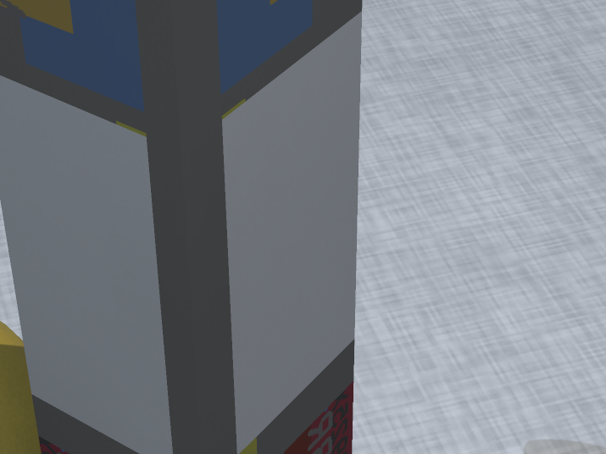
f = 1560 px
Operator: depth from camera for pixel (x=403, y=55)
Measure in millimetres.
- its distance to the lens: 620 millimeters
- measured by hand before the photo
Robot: 620
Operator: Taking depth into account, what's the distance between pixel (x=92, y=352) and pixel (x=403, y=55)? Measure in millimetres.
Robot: 323
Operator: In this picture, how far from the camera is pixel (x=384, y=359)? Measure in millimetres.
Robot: 484
